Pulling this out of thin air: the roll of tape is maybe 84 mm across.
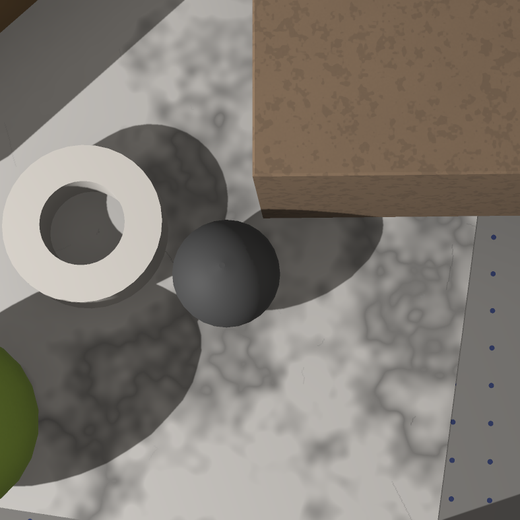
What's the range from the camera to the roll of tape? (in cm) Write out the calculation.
Physical span ≈ 6.2 cm
Endpoints: (27, 168), (143, 285)
Span in the image = sqrt((143 - 27)^2 + (285 - 168)^2) = 165 px
Focal length ≈ 1240 px
Distance from the camera = focal length * physical span / span in the image = 1240 * 6.2 / 165 = 46.6 cm
